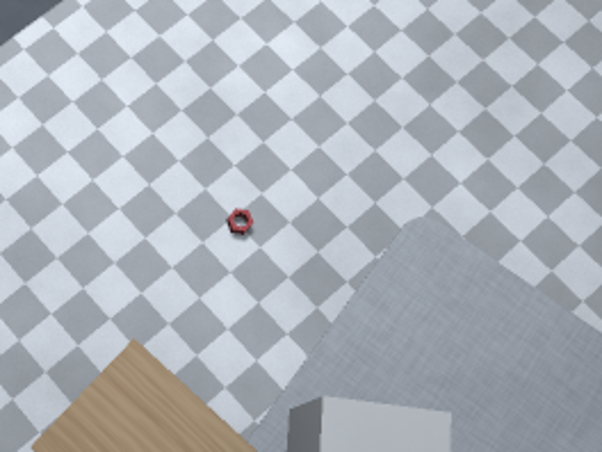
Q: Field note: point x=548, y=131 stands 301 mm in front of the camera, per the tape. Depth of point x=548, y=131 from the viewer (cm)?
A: 30.1
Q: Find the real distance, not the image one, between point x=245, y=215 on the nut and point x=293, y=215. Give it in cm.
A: 1.7
